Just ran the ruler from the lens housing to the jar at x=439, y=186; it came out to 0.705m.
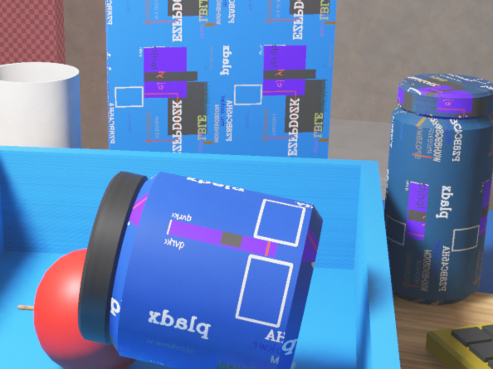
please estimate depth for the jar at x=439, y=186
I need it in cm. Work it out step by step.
Distance = 70.5 cm (from the question)
There's nothing to calculate: the depth is 70.5 cm.
